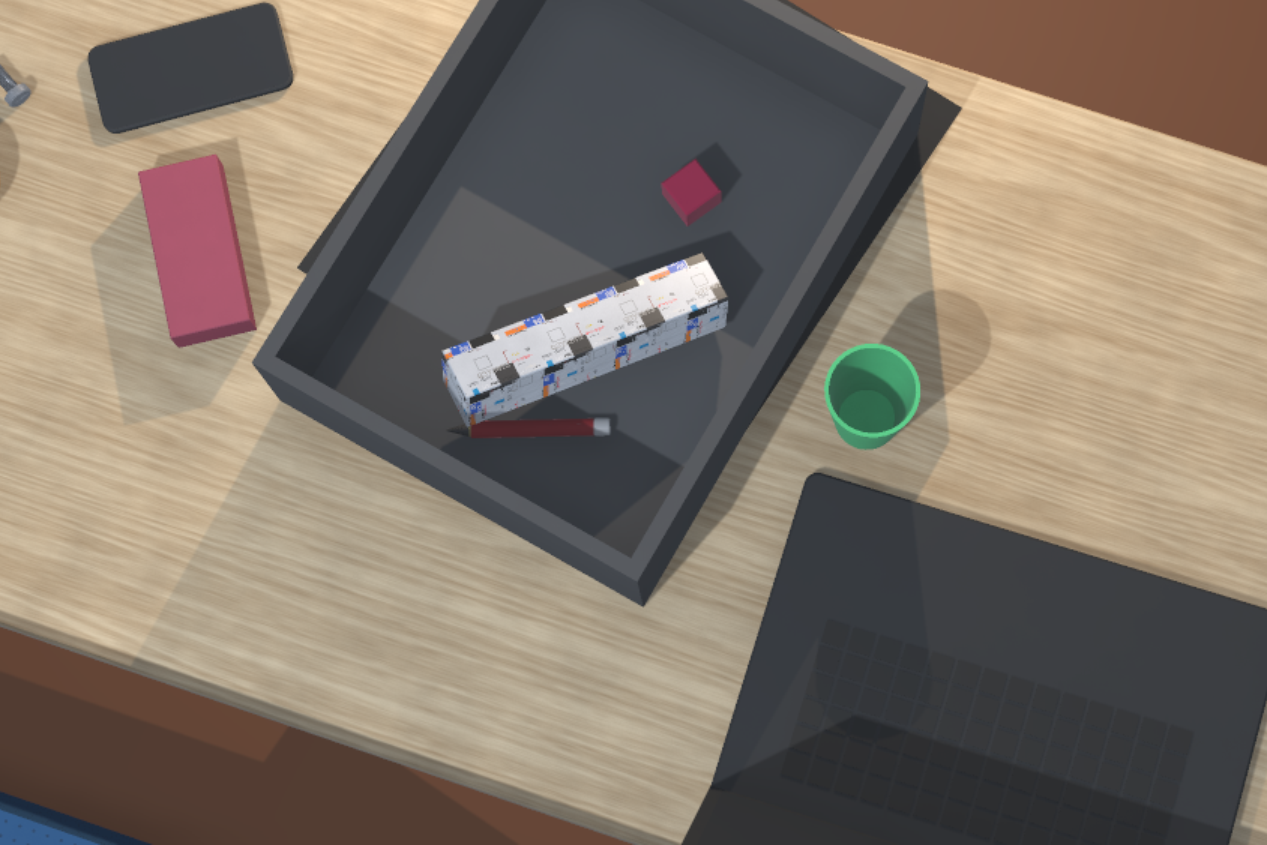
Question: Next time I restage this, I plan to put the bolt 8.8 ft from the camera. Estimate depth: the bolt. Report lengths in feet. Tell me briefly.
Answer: About 6.6 ft from the camera.

